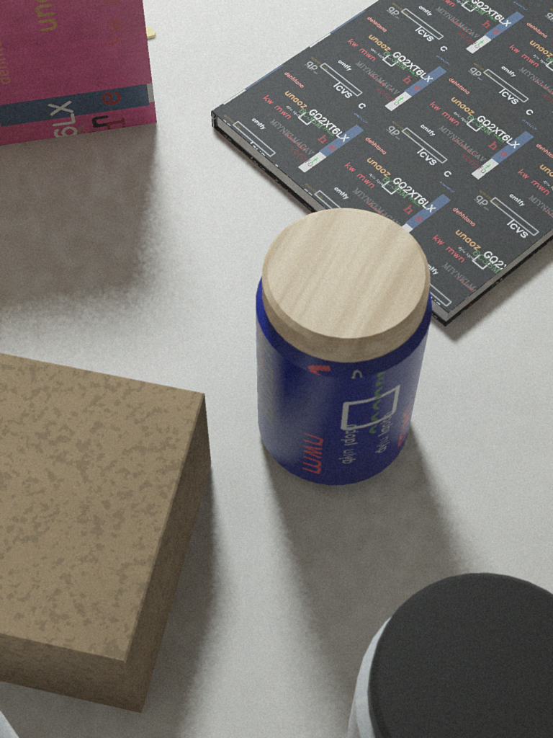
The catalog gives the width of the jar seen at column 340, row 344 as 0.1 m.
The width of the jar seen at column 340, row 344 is 0.1 m.
